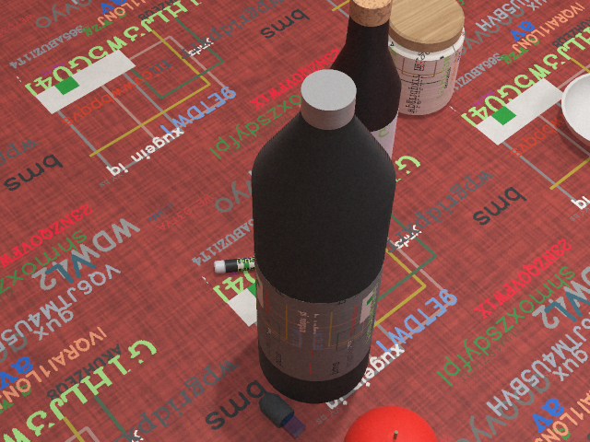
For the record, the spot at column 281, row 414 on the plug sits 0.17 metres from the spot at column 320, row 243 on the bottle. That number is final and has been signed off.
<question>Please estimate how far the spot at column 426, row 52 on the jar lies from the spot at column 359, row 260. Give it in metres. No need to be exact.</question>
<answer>Straight-line distance, the spot at column 426, row 52 on the jar to the spot at column 359, row 260: 0.25 metres.</answer>
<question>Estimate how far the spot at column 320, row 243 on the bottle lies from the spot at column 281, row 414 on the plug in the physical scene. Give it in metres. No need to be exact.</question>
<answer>The vector from the spot at column 281, row 414 on the plug to the spot at column 320, row 243 on the bottle has a length of 0.17 metres.</answer>
